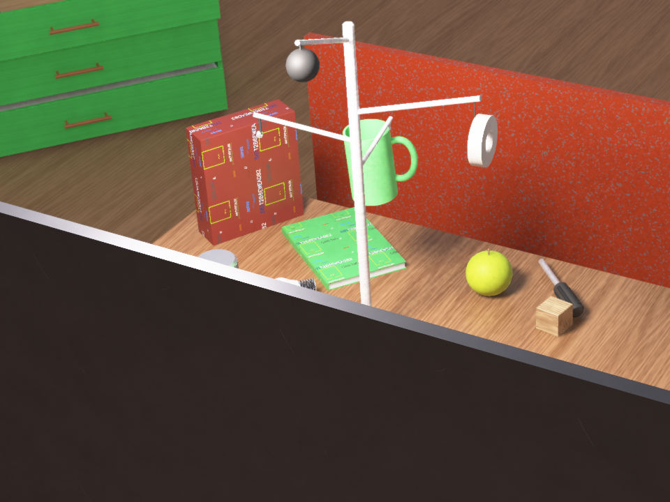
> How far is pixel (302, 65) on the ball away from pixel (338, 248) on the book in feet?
2.2
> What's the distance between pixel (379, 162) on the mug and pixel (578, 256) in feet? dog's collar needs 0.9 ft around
2.2
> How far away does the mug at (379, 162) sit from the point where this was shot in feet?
7.6
